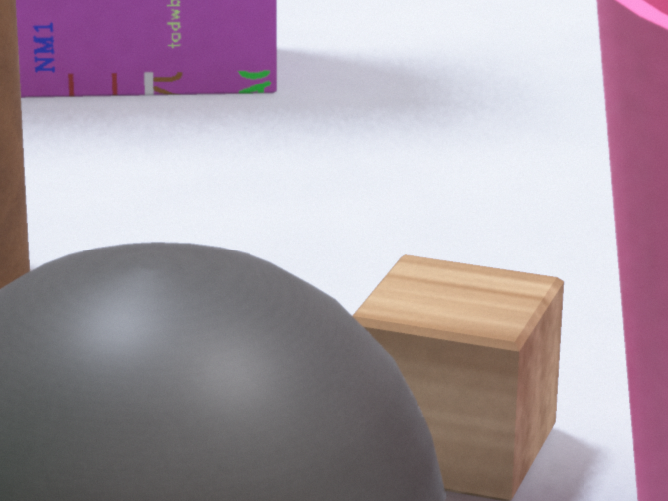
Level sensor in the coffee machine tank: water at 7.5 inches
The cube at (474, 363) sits 12.7 inches from the camera.
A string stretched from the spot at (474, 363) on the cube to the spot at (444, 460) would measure 0.7 inches.
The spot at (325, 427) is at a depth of 9.2 inches.
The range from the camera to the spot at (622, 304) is 11.3 inches.
